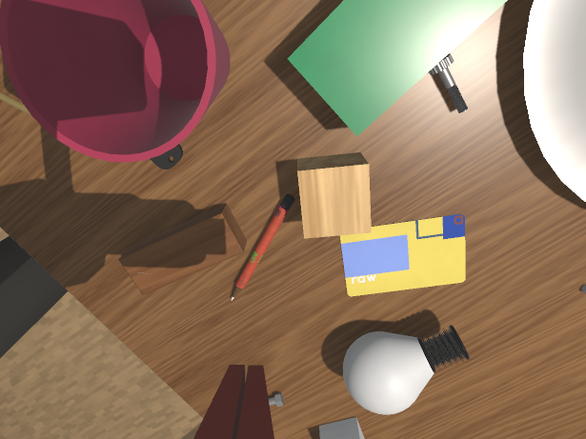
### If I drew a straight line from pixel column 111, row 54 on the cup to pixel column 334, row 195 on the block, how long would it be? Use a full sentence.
The direct distance between pixel column 111, row 54 on the cup and pixel column 334, row 195 on the block works out to 5.6 inches.

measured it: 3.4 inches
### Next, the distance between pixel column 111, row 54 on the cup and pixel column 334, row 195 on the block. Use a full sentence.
The segment joining pixel column 111, row 54 on the cup and pixel column 334, row 195 on the block has a length of 3.4 inches.

